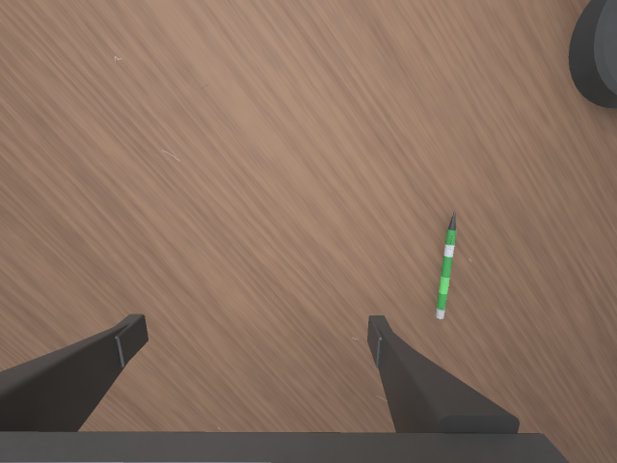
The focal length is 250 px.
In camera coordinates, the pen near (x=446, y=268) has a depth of 0.216 meters.
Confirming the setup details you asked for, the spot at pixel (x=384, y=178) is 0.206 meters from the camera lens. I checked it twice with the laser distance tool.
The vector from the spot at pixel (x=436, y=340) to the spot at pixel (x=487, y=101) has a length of 0.211 meters.
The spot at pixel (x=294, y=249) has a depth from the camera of 0.22 meters.
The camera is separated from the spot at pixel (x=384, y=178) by 0.206 meters.
